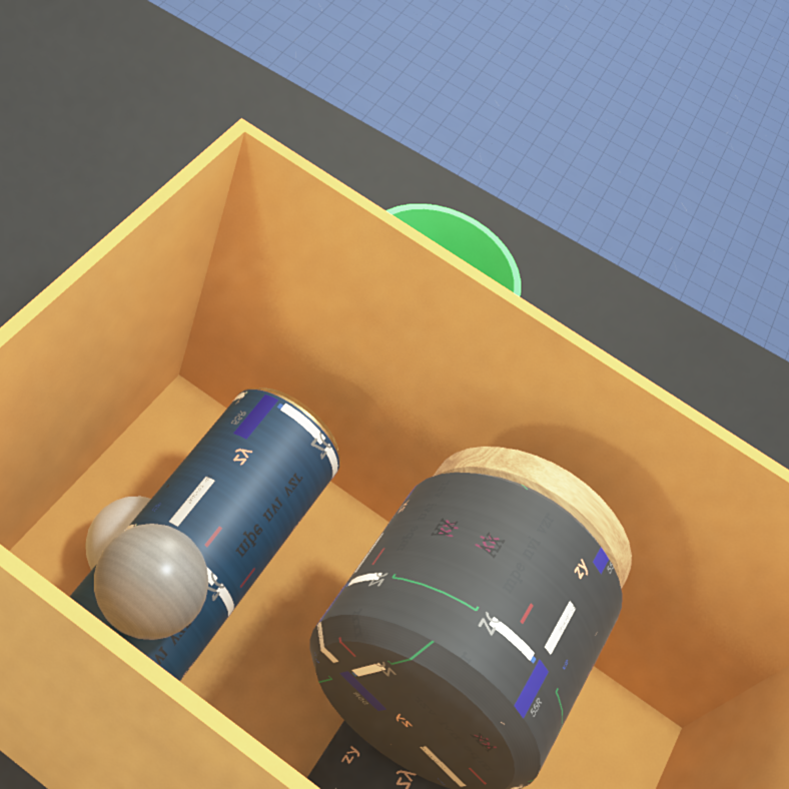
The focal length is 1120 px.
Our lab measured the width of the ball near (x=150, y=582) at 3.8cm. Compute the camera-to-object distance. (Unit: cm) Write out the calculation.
Physical size ≈ 3.8 cm (given)
Opposite edges: (94, 581), (207, 581)
Size in pixels = 207 − 94 = 113 px
Distance from the camera = focal length × physical size / size in pixels = 1120 × 3.8 / 113 = 37.7 cm
